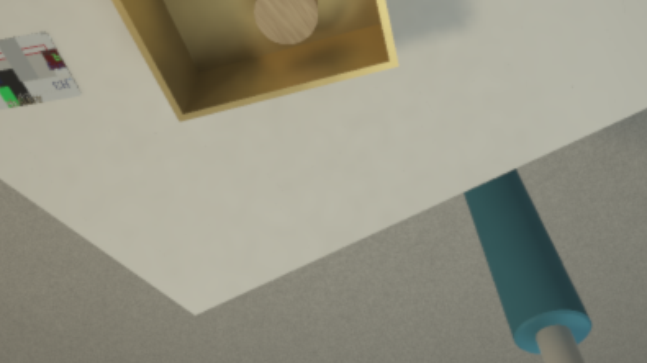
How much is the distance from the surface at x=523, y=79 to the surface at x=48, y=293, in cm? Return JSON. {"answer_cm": 157.6}
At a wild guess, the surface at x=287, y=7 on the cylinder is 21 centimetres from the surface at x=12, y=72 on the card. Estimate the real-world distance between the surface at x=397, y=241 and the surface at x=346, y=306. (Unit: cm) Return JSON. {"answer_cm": 33}
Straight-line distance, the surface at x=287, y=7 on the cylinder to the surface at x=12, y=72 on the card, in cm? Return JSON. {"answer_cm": 22.3}
